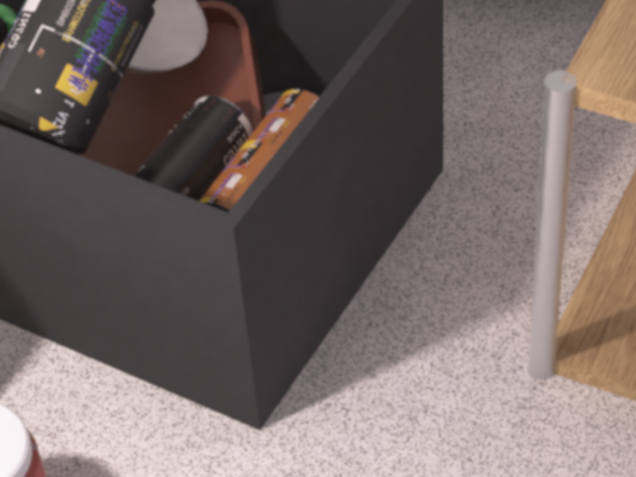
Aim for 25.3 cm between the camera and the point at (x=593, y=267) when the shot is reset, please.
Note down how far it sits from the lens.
138.9 cm.
